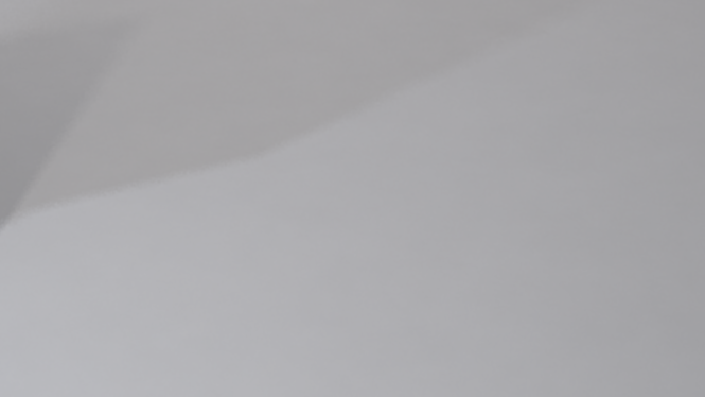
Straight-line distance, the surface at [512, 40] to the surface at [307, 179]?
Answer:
41.1 centimeters
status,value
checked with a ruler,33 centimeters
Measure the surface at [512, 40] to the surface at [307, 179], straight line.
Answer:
33 centimeters
